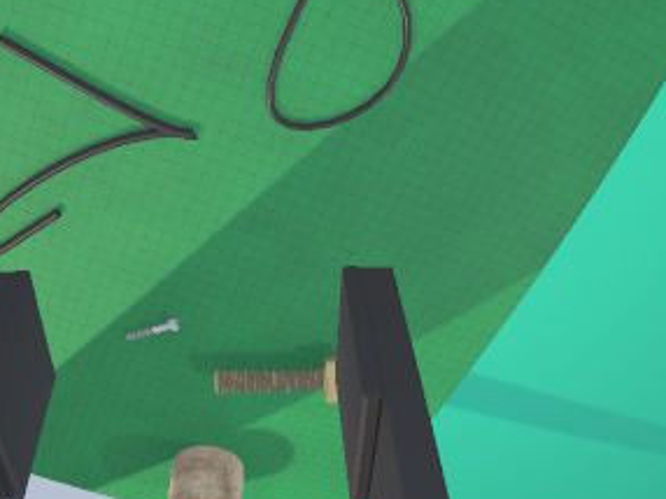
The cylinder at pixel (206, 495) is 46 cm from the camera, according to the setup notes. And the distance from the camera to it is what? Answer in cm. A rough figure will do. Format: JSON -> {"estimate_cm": 46}
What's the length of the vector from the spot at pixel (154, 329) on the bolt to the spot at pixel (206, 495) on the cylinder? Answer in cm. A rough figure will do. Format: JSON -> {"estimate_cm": 12}
